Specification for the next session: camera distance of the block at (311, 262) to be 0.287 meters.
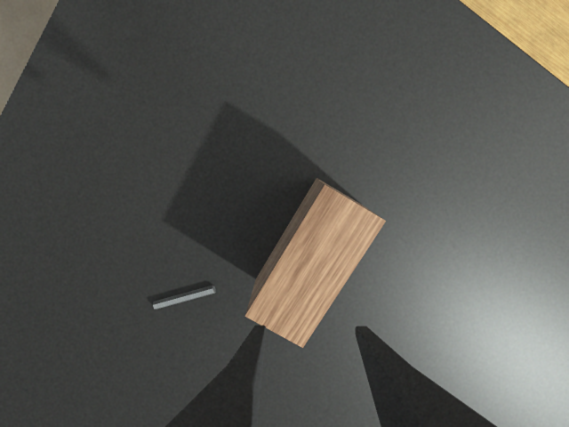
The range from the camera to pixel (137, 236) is 0.276 meters.
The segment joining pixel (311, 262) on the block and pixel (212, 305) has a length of 0.123 meters.
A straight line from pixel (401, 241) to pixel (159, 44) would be 0.248 meters long.
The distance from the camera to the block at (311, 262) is 0.207 meters.
